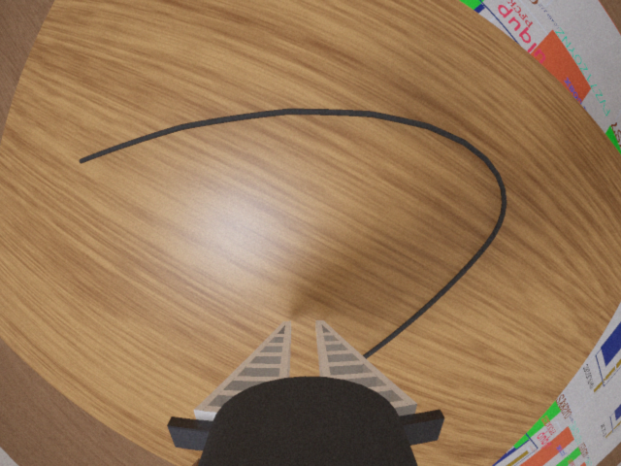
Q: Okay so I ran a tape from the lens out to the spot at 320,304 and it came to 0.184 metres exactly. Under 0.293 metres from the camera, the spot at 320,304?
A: yes
